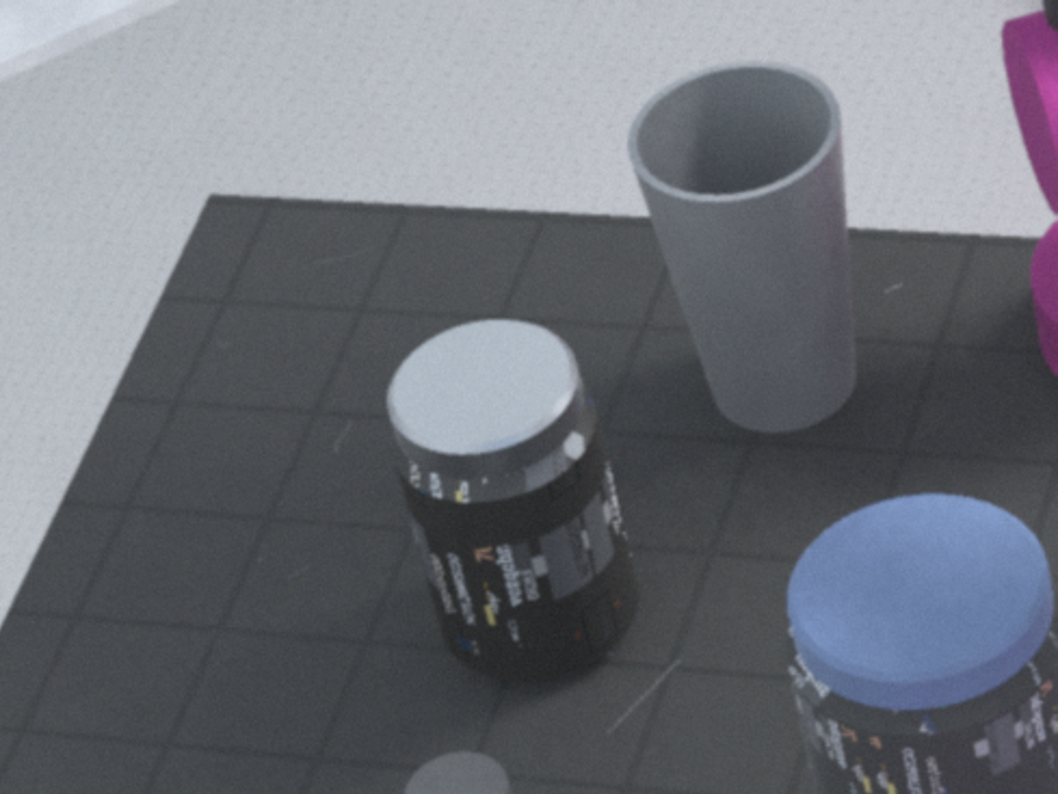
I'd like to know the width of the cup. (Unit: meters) 0.06m
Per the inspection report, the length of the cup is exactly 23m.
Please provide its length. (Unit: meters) 23m can't be right. It looks like about 0.12m.
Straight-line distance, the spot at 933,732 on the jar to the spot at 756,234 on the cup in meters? 0.25m
